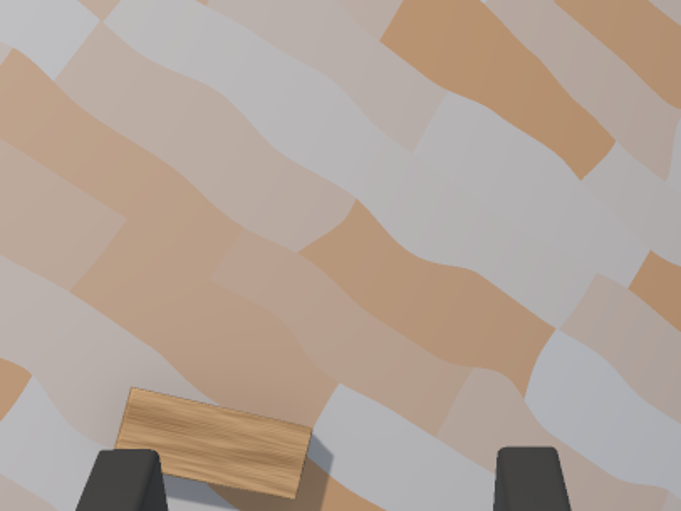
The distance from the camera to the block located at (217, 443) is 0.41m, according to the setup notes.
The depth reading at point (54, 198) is 0.42m.
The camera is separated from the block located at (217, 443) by 0.41m.
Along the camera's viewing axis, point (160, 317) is 0.43m out.
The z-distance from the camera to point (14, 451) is 0.4m.
